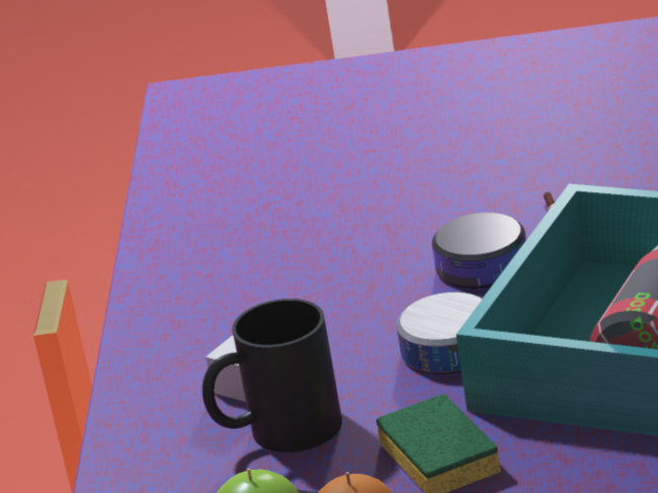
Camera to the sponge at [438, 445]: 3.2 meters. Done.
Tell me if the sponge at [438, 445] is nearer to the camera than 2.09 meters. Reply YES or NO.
NO
